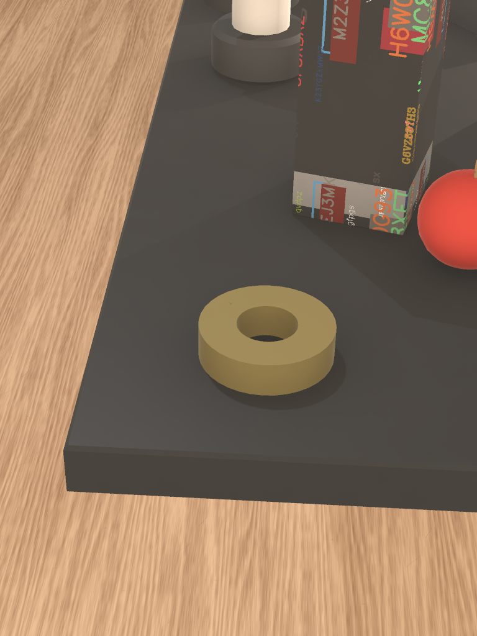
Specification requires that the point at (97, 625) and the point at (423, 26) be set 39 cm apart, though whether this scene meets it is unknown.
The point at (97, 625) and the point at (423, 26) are 96.7 cm apart.
